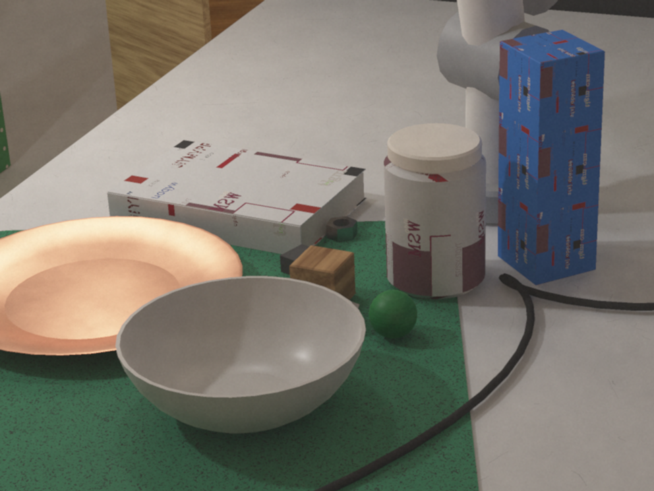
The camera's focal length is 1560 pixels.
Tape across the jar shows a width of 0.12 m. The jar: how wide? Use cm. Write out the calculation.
Physical size = 12.0 cm (from the question)
There's nothing to calculate: the width is 12.0 cm.
